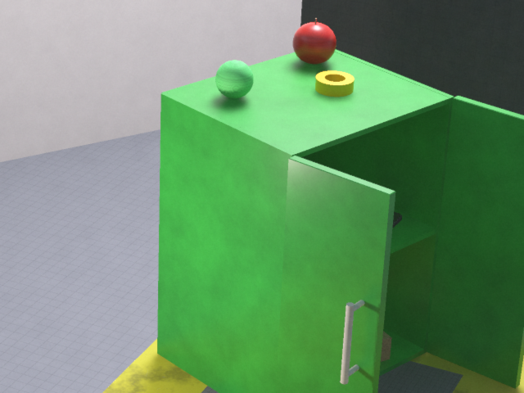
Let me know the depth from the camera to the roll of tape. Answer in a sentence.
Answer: The camera sees the roll of tape at a depth of 2.31 metres.
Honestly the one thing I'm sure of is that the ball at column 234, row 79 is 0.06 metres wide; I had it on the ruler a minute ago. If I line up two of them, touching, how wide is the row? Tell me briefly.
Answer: That would be 0.12 metres.
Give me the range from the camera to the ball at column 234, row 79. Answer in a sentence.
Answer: In camera coordinates, the ball at column 234, row 79 has a depth of 2.43 metres.
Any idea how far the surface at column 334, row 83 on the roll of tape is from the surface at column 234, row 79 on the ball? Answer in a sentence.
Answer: As the crow flies, the surface at column 334, row 83 on the roll of tape to the surface at column 234, row 79 on the ball is 0.17 metres.
